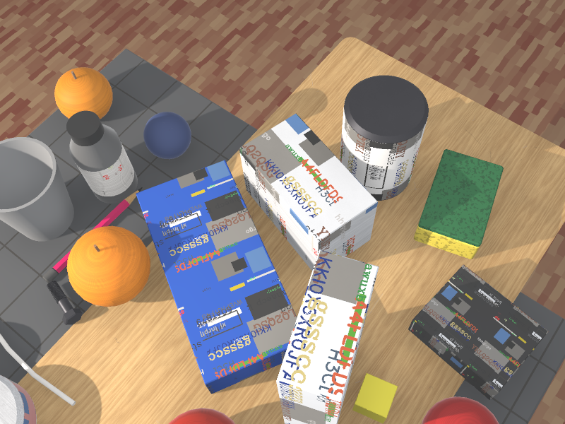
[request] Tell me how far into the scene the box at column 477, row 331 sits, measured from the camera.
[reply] ~52.8 centimeters
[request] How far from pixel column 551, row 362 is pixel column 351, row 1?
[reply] ~148.1 centimeters
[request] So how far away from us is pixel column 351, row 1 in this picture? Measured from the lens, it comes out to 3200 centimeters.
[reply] That 3200 centimeters doesn't fit this picture. I'd estimate 182.2 centimeters.
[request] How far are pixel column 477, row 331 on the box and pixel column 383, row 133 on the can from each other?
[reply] ~18.7 centimeters
